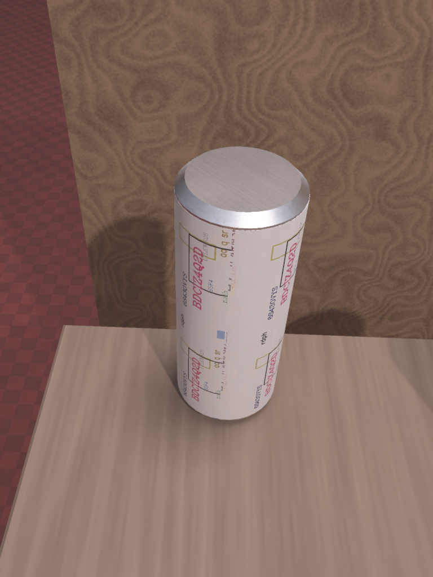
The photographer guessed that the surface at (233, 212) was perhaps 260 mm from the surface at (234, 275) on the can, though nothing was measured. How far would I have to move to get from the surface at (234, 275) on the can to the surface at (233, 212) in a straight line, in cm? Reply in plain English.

A straight line from the surface at (234, 275) on the can to the surface at (233, 212) would be 2.7cm long.

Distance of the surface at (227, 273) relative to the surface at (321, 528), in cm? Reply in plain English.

Going straight from the surface at (321, 528) to the surface at (227, 273) covers 12.9cm.

